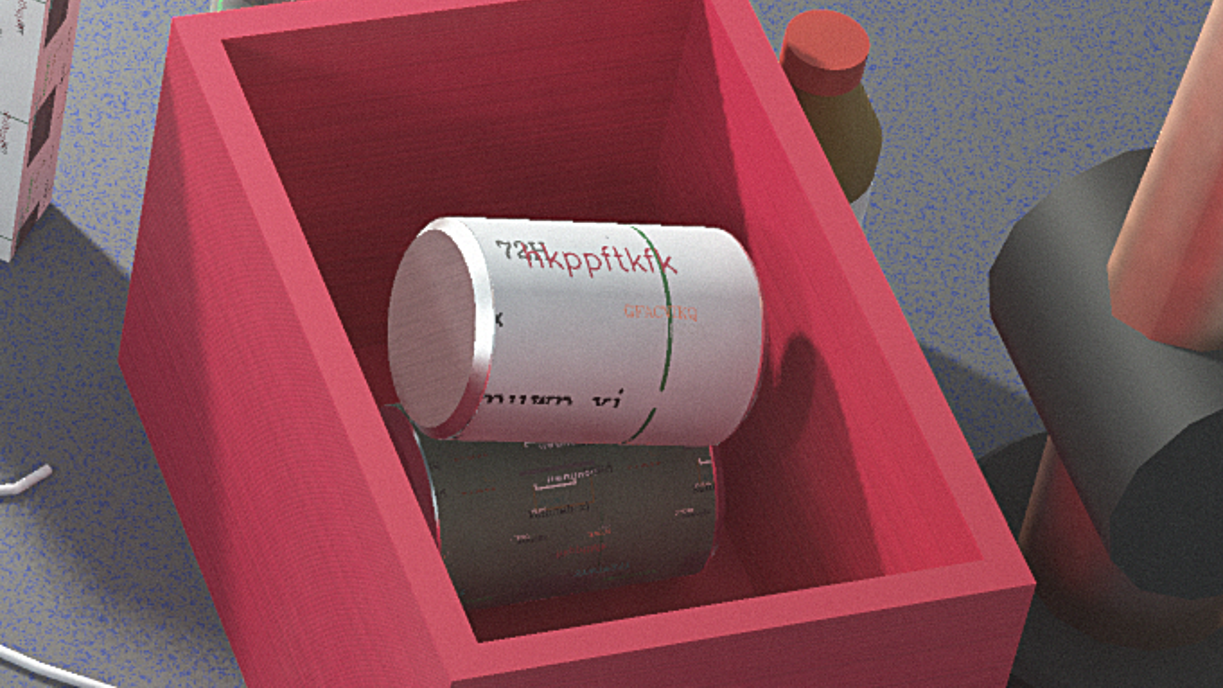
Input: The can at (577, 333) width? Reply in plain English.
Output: Looks like 0.07 m.
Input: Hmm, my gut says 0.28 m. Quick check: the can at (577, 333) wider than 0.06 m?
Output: Yes
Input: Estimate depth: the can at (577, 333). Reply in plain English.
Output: About 2.43 m.
